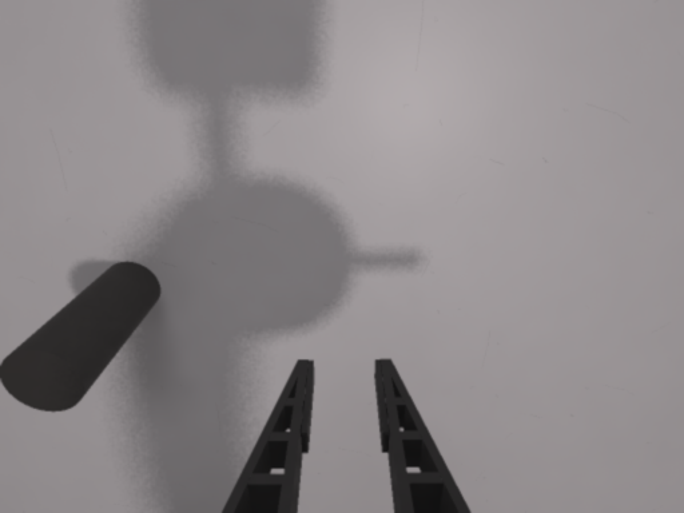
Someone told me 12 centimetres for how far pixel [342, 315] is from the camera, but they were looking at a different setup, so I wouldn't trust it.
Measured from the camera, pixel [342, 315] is 20.1 centimetres away.
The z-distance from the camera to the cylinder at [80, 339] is 13.8 centimetres.
